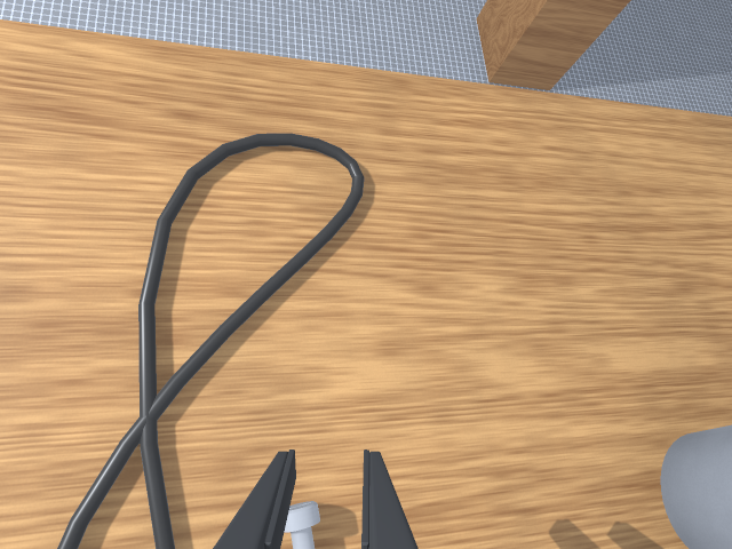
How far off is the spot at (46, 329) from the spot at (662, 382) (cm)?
About 29cm apart.
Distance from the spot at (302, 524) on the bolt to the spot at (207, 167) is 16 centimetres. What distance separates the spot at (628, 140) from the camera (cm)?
It's 31.6cm away.
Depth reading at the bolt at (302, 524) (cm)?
17.7cm from the camera.
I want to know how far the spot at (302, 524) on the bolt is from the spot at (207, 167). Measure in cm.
From what you told me, 16cm.
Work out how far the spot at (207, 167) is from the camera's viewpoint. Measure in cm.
The camera is 22.5cm from the spot at (207, 167).
